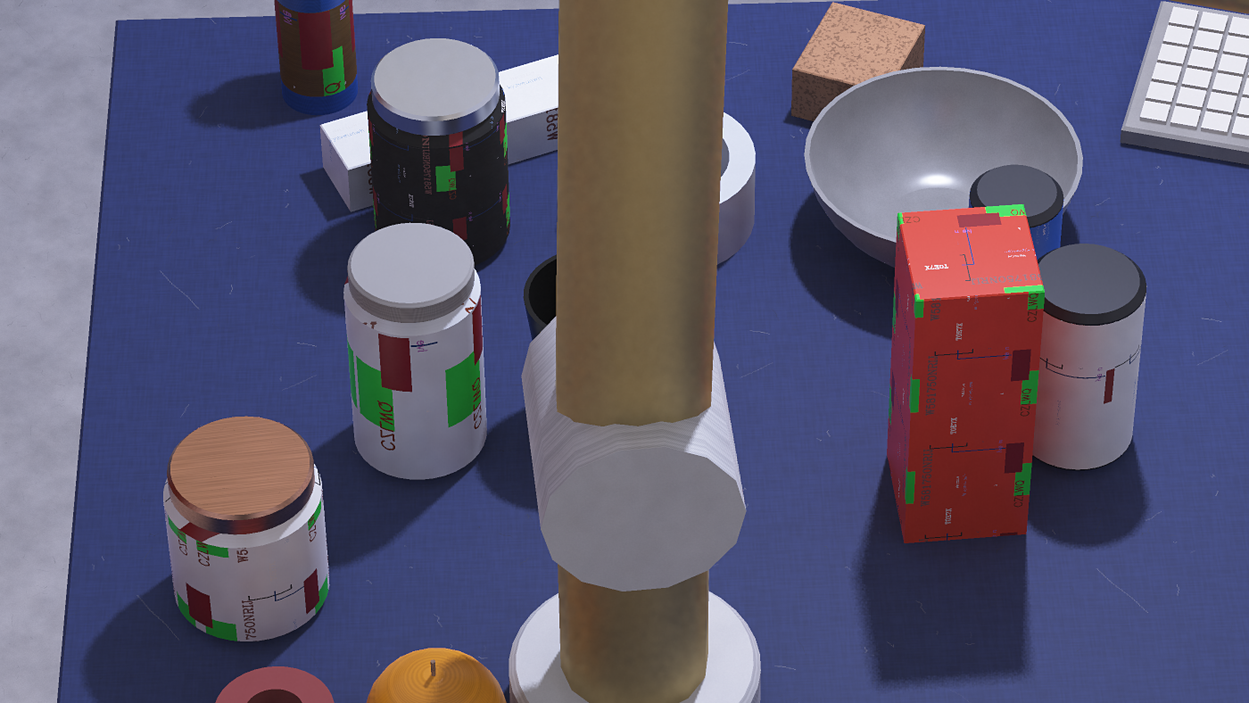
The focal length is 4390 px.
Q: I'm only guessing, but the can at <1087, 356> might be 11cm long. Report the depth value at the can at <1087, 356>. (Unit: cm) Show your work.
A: Real size ≈ 13.2 cm
Edge pixels: (1086, 470), (1092, 245)
Size in pixels = √((1092 - 1086)² + (470 - 245)²) = 225 px
Depth = focal length × real size / size in pixels = 4390 × 13.2 / 225 = 257.5 cm
